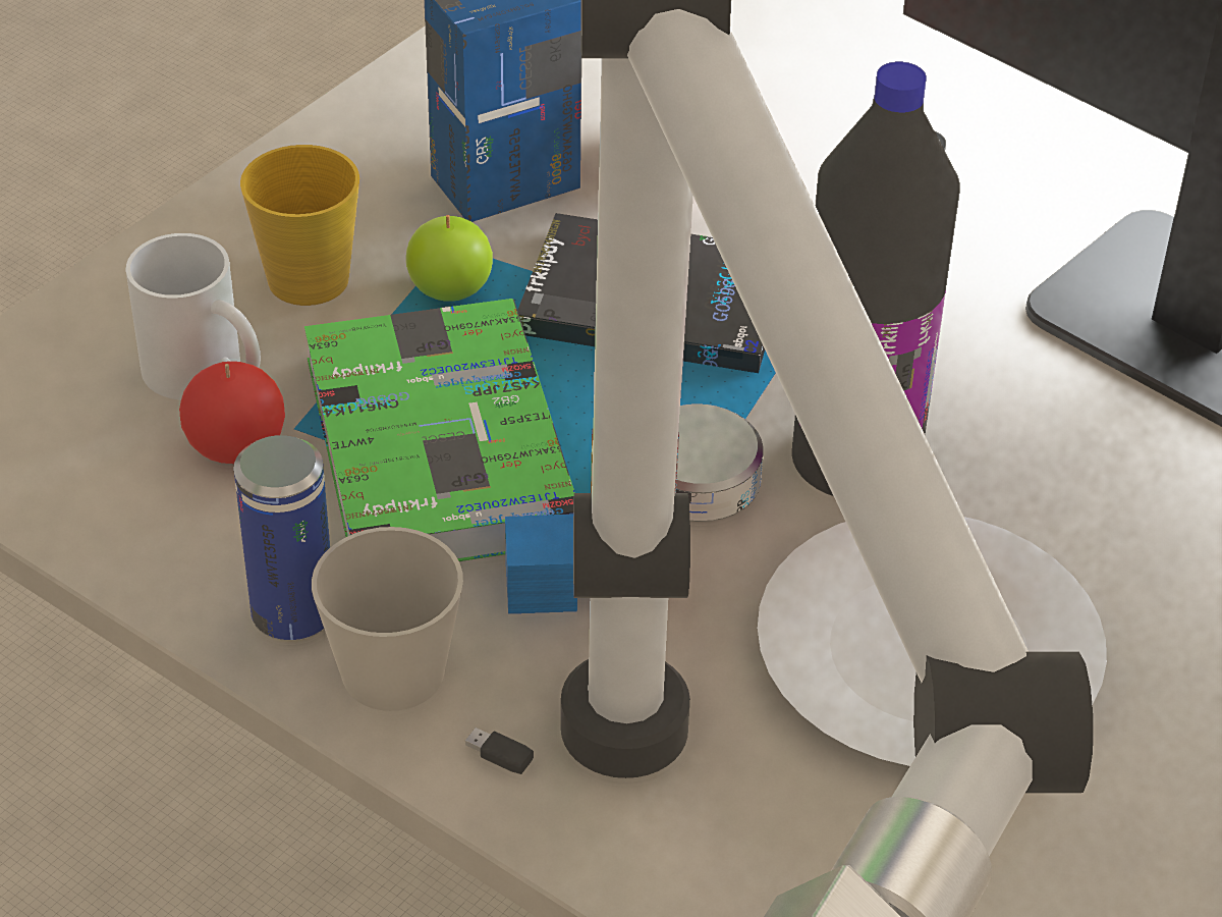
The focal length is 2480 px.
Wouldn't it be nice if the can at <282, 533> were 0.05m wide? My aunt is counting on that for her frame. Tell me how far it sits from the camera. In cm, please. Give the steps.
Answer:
Physical span ≈ 5.1 cm
Opposite edges: (243, 542), (328, 533)
Span in pixels = √((328 − 243)² + (542 − 533)²) = 85 px
Distance = focal length × physical span / span in pixels = 2480 × 5.1 / 85 = 148.8 cm
